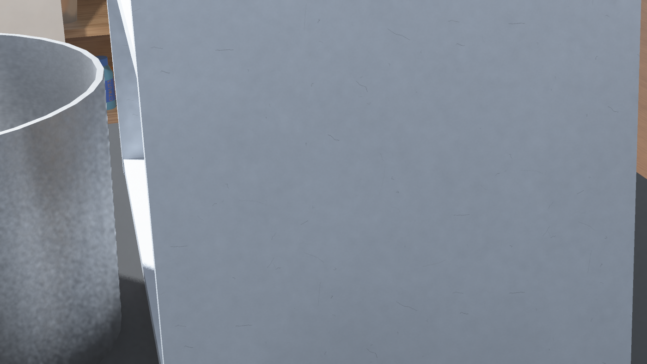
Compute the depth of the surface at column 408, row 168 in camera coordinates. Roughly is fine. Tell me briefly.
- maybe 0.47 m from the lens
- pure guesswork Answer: About 0.54 m.
